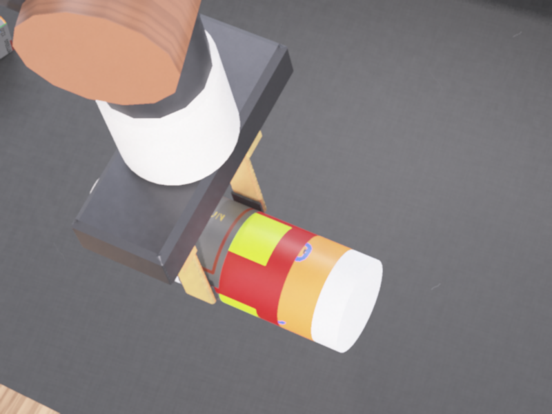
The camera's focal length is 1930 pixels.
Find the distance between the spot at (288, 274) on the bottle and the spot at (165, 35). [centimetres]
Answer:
26 centimetres
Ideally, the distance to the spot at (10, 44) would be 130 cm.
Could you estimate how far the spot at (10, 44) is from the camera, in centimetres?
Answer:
138.3 centimetres
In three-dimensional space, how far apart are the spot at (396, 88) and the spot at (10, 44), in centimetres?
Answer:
27.7 centimetres
